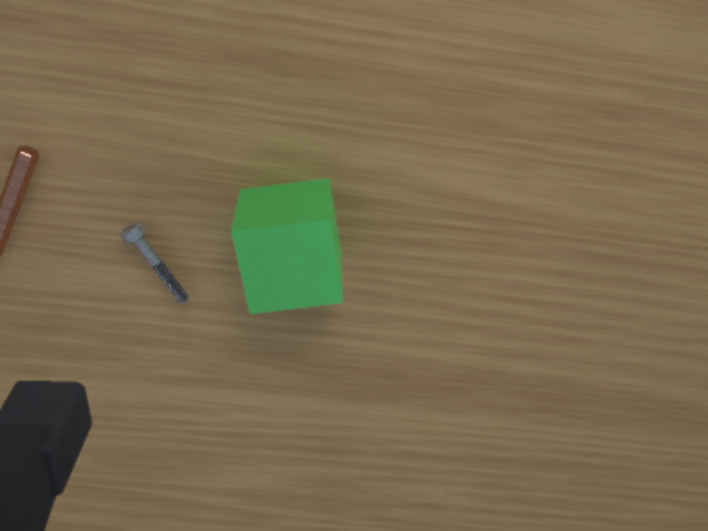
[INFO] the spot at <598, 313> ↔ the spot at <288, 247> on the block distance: 145mm.
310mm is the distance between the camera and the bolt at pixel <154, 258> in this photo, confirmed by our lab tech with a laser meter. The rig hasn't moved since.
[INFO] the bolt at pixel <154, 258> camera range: 310mm.
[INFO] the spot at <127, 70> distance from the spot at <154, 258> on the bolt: 71mm.
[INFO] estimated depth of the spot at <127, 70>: 280mm.
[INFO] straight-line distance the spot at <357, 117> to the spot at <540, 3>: 73mm.
